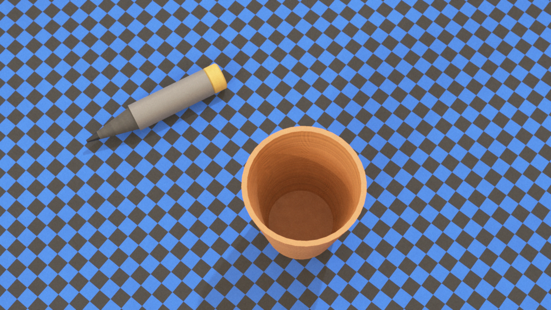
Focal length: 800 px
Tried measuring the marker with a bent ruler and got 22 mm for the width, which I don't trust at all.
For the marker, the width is 18 mm.
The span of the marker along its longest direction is 101 mm.
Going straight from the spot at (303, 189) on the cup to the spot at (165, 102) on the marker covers 108 mm.
